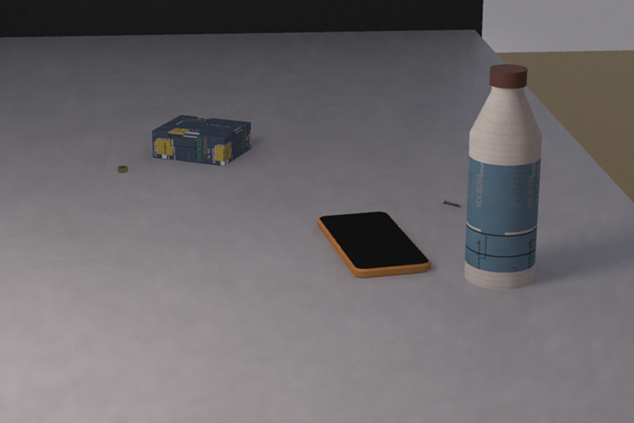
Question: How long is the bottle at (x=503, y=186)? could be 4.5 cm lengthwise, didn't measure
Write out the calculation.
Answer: Depth ≈ 112.5 cm
Edge pixels: (498, 289), (509, 64)
Span in the image = √((509 - 498)² + (289 - 64)²) = 225 px
Focal length ≈ 1390 px
True span = depth · span in the image / focal length = 112.5 · 225 / 1390 = 18.2 cm
